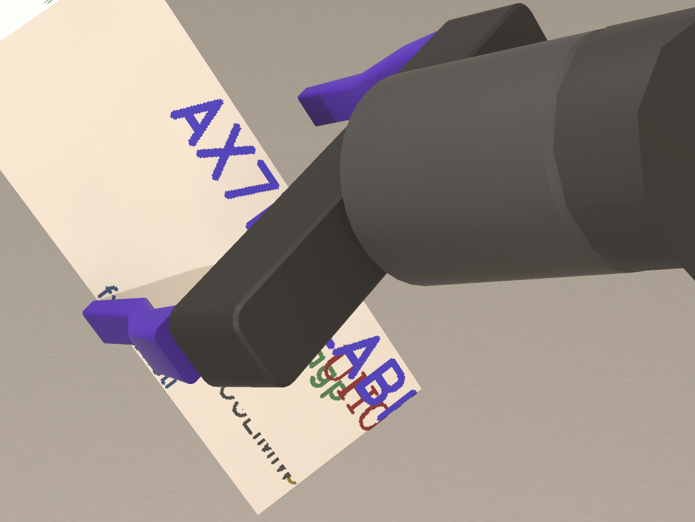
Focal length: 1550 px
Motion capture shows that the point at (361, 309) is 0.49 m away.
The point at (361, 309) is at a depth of 0.49 m.
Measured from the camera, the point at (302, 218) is 0.404 m away.
